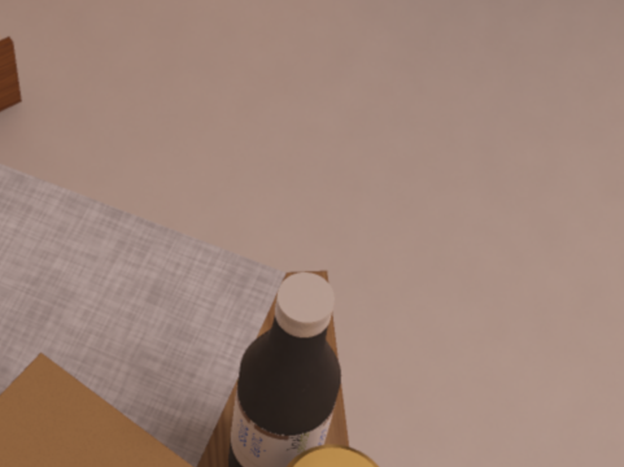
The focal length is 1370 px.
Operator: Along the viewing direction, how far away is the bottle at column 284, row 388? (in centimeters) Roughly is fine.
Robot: 77
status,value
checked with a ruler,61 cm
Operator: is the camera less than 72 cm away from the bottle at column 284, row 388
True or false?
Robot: true
